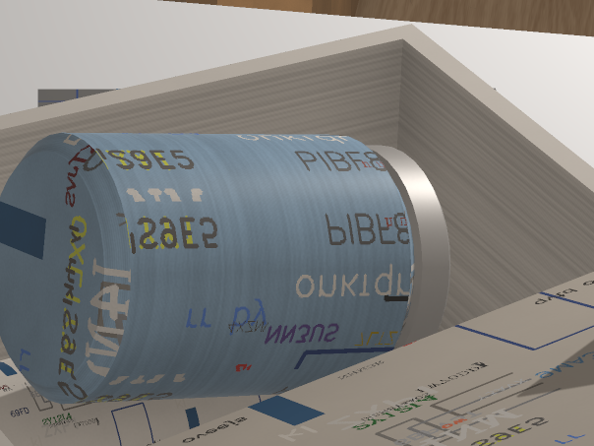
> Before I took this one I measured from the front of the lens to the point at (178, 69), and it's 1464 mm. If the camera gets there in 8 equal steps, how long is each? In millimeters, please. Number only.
183
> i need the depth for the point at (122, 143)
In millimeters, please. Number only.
1053
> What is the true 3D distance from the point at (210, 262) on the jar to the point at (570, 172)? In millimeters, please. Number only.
162
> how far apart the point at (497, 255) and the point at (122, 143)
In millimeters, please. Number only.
200
